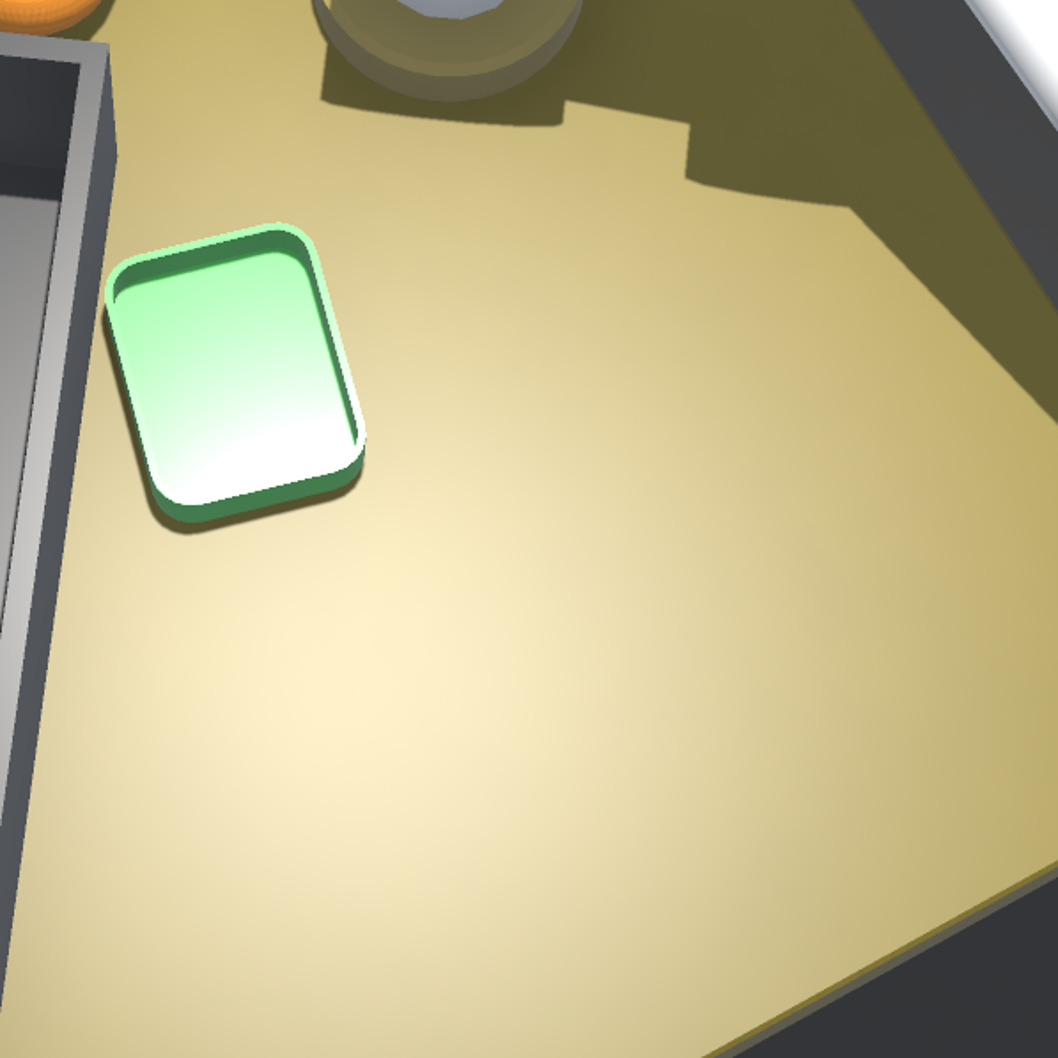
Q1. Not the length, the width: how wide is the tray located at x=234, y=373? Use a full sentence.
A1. For the tray located at x=234, y=373, the width is 0.3 feet.

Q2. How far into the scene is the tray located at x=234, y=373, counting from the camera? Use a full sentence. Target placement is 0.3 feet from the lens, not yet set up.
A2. The distance from the camera to the tray located at x=234, y=373 is 6.8 feet.

